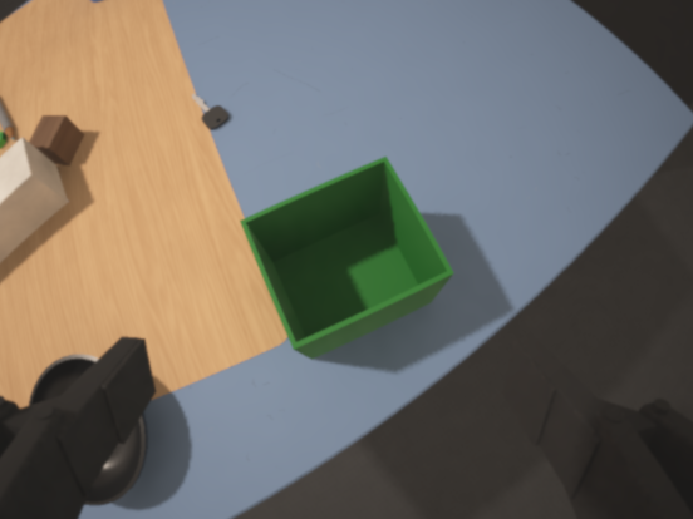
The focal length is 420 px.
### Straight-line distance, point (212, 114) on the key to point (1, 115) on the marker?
approx. 298 millimetres

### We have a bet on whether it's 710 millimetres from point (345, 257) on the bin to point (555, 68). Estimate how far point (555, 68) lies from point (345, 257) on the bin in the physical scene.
approx. 290 millimetres

